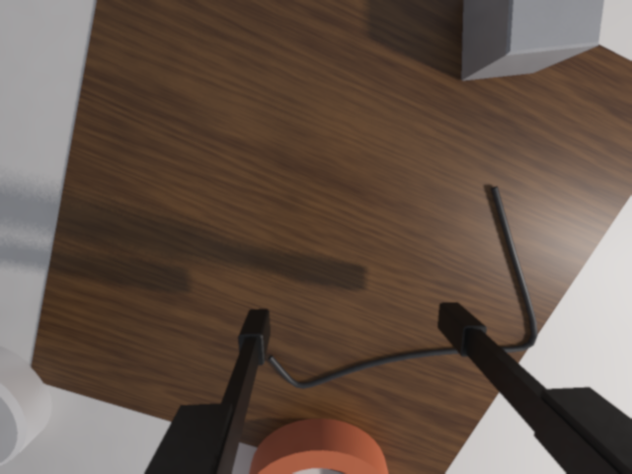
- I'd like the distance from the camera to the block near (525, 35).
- Approximately 0.114 meters
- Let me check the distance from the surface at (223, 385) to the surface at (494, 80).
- Approximately 0.254 meters
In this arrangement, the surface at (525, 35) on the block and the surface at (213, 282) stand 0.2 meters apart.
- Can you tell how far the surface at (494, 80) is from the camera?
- Approximately 0.154 meters
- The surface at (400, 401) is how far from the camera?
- Approximately 0.206 meters
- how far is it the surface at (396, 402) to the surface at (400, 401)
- Approximately 0.003 meters
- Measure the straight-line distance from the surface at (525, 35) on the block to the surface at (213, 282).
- 0.2 meters
